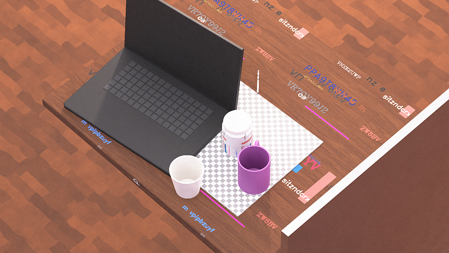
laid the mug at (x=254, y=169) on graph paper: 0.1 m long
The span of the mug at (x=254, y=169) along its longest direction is 0.1 m.
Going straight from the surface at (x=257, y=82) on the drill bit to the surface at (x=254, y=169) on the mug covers 0.2 m.
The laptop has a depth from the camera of 3.2 m.
